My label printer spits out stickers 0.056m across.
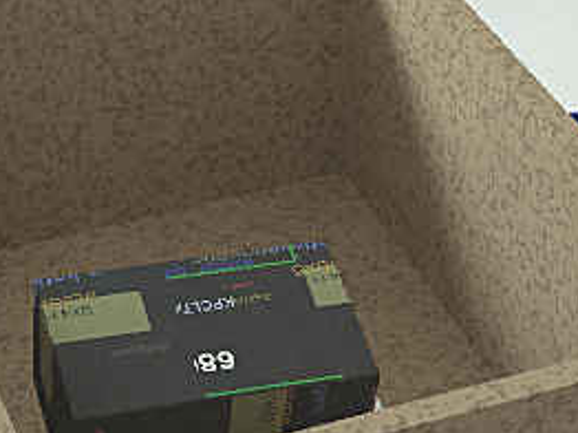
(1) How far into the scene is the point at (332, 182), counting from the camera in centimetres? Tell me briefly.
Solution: The point at (332, 182) sits 123.1 centimeters from the camera.
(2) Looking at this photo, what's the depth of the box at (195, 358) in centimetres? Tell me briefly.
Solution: The camera depth at the box at (195, 358) is 89.1 centimeters.
